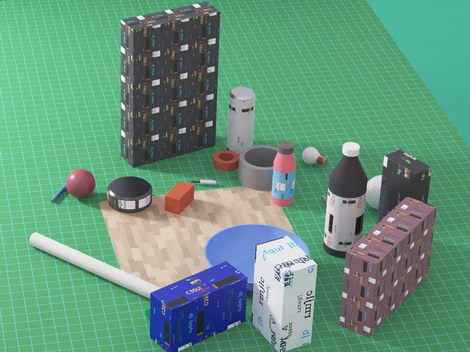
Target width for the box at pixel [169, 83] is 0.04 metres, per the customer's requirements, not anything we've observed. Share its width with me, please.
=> about 0.2 metres
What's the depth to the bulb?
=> about 2.94 metres
